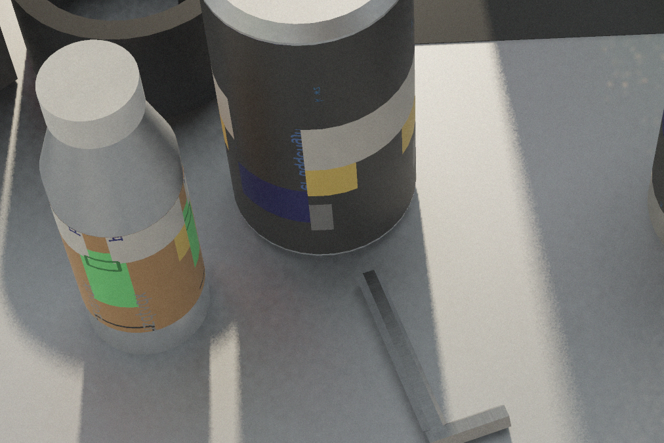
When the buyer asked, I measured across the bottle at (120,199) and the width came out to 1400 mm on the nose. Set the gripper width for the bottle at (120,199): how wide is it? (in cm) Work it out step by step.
1400 mm can't be right, so I'll go by the picture.
Distance ≈ 48.8 cm
Edges: (52, 212), (186, 181)
Size in the image = sqrt((186 - 52)^2 + (212 - 181)^2) = 138 px
Focal length ≈ 1590 px
True size = distance * size in the image / focal length = 48.8 * 138 / 1590 = 4.2 cm
